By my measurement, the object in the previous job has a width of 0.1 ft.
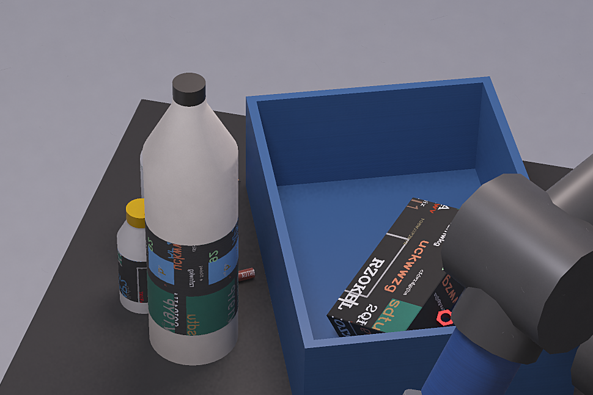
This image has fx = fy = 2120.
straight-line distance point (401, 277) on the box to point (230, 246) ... 0.6 ft.
